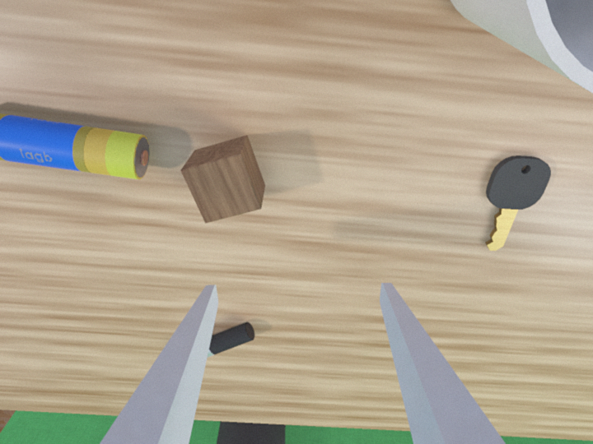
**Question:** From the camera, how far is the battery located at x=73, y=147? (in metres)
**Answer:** 0.144 m

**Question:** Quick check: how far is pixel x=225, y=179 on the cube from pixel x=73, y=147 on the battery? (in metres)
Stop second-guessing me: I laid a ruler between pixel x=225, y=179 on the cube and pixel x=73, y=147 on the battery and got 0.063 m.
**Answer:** 0.063 m

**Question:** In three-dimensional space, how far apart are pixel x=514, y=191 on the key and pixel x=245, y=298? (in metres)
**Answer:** 0.15 m

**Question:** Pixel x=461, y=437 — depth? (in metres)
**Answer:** 0.089 m

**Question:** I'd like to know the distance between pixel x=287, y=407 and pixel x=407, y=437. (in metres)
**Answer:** 0.362 m

